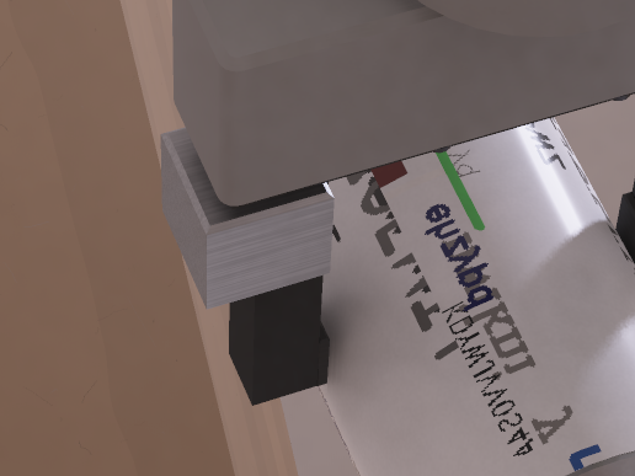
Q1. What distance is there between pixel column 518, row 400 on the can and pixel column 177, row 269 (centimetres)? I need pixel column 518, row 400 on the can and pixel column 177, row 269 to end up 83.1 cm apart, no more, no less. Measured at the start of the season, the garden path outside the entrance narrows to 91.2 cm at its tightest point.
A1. 77.1 cm

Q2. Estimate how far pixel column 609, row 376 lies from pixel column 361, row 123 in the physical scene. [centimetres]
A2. 7.7 cm

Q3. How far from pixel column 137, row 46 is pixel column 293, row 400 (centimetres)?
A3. 163.9 cm

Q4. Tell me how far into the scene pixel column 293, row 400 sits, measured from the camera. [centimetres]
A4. 288.4 cm

